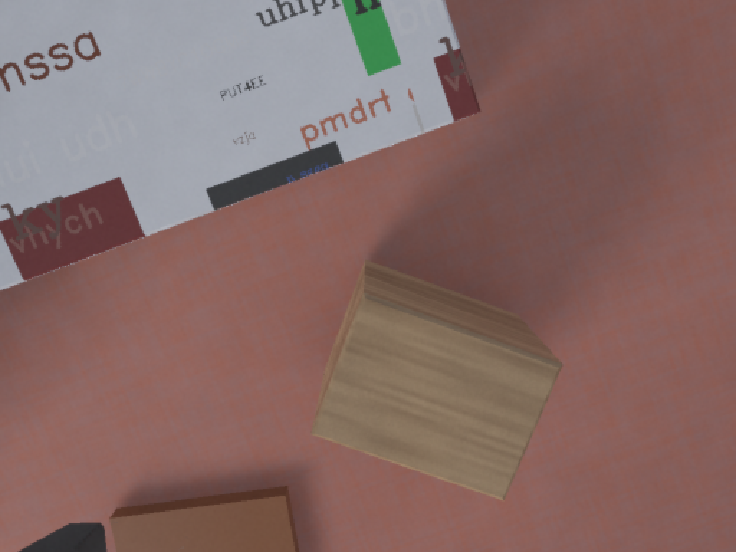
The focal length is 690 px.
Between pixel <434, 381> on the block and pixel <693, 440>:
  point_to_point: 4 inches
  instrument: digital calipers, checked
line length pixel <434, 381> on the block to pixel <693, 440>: 4 inches
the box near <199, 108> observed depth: 5.7 inches
